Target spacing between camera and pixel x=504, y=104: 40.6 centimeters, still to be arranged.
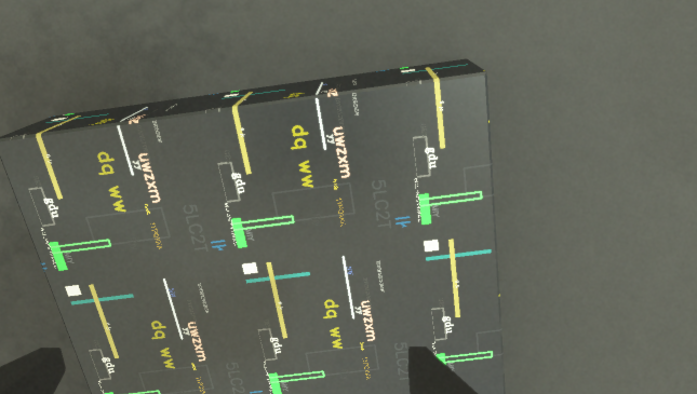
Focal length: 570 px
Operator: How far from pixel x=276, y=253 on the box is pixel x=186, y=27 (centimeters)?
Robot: ~8.2 centimeters
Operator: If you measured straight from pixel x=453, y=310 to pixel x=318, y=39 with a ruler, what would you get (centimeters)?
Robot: The distance is about 10.2 centimeters.
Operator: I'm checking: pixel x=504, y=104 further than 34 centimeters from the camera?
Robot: No.
